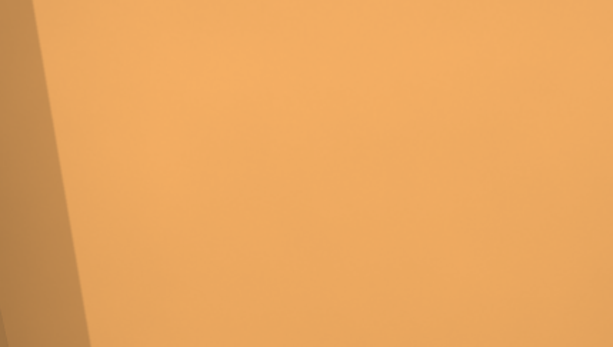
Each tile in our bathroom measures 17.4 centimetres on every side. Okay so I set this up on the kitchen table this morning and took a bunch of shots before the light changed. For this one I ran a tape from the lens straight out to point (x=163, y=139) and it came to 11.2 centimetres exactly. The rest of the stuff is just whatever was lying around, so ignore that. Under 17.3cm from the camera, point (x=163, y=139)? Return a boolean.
true
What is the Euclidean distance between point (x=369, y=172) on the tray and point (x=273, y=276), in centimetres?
2.6cm
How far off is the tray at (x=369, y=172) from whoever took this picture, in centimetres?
11.5cm from the camera.
